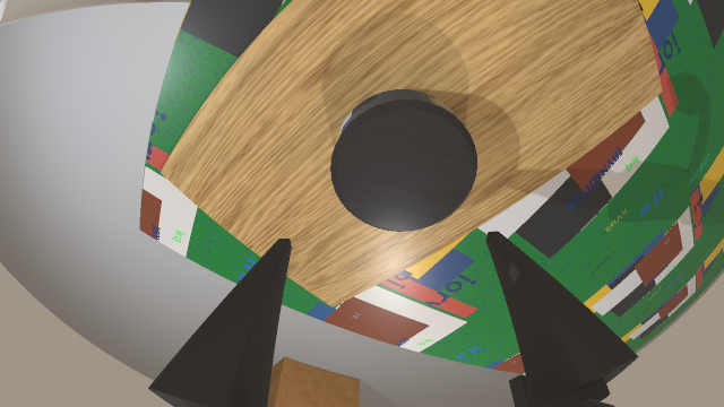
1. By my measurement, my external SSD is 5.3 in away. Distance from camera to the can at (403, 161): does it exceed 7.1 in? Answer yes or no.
no
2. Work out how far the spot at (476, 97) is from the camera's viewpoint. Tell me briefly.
Depth: 6.4 in.
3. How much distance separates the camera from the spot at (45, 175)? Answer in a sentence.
It's about 36 in away.
